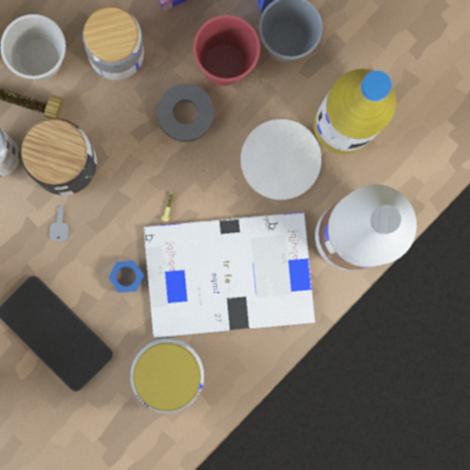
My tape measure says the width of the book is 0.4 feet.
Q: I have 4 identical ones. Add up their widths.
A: That would be 1.6 feet.
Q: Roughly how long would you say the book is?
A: 0.6 feet end to end.
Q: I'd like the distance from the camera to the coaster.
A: 4.9 feet.
